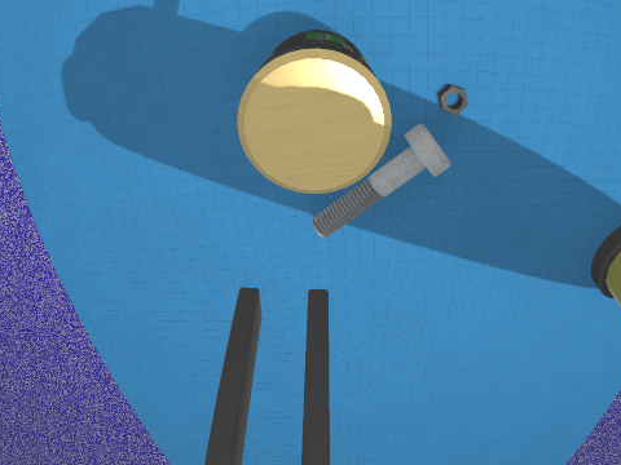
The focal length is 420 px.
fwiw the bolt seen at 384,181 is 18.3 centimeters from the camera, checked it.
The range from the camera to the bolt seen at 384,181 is 18.3 centimeters.
